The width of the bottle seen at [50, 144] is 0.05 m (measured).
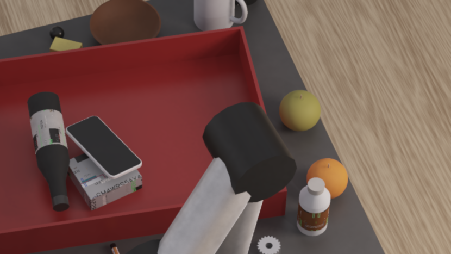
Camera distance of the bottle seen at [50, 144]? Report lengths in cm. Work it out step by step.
Real size ≈ 5.0 cm (your figure)
Opposite edges: (35, 154), (67, 149)
Size in the image = √((67 - 35)² + (154 - 149)²) = 32 px
Focal length ≈ 1600 px
Depth = focal length · real size / size in the image = 1600 · 5.0 / 32 = 250.0 cm
